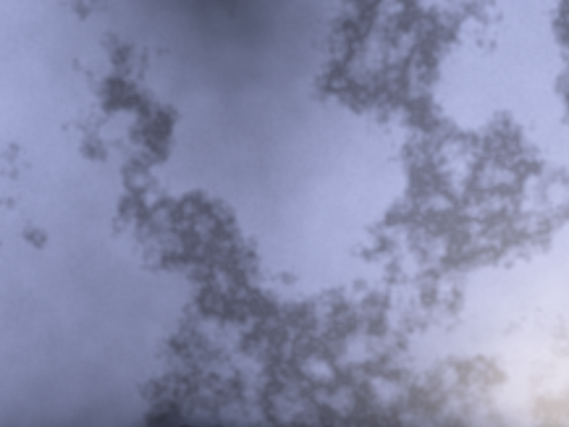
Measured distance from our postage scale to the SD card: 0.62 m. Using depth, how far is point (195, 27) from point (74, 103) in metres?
0.031 m
